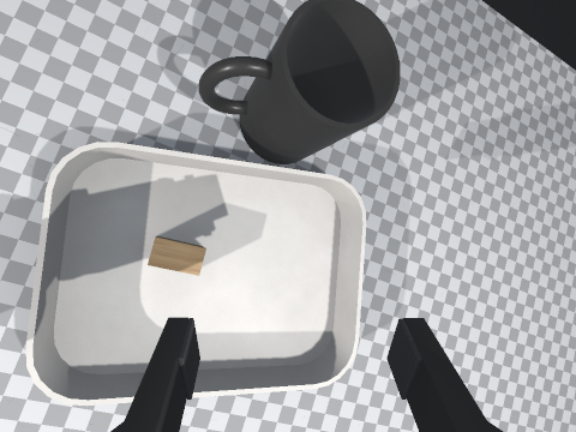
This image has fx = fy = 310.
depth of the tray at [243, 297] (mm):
245
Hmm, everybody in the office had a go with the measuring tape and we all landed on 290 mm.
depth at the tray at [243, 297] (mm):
290
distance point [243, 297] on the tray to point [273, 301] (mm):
30
